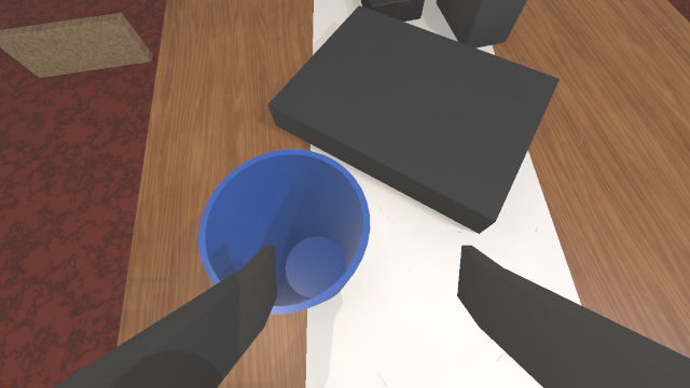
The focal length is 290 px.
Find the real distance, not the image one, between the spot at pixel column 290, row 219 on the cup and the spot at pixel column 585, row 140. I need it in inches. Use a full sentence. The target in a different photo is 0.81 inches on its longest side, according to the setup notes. The Euclidean distance from the spot at pixel column 290, row 219 on the cup to the spot at pixel column 585, row 140 measures 11 inches.
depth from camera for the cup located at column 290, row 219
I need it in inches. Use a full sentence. In camera coordinates, the cup located at column 290, row 219 has a depth of 7.9 inches.
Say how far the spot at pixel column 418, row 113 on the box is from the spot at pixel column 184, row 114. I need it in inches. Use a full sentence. The segment joining the spot at pixel column 418, row 113 on the box and the spot at pixel column 184, row 114 has a length of 9.3 inches.
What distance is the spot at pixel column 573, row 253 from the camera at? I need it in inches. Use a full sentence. The range from the camera to the spot at pixel column 573, row 253 is 8.9 inches.
